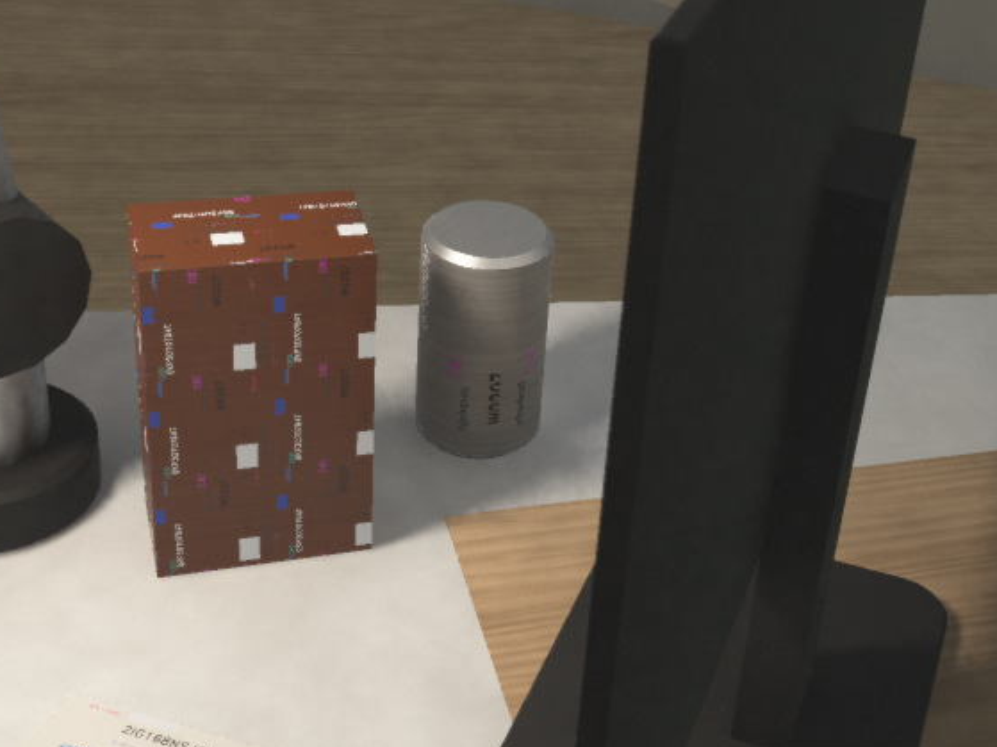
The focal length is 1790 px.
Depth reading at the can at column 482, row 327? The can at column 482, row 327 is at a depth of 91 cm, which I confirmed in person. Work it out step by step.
Depth ~ 91.0 cm (from the question)
Answer: 91.0 cm
